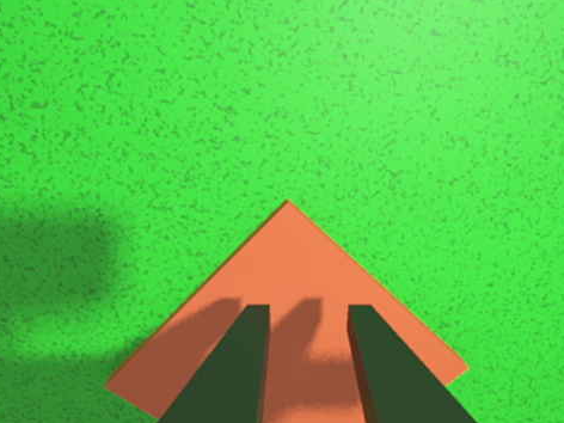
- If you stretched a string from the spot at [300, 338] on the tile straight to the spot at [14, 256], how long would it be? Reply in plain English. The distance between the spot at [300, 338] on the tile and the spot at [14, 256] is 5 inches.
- Measured point to point, the spot at [300, 338] on the tile and the spot at [14, 256] are 5 inches apart.
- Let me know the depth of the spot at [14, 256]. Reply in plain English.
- The spot at [14, 256] sits 6 inches from the camera.
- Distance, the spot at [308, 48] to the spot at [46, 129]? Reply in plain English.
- From the spot at [308, 48] to the spot at [46, 129] it is 4 inches.
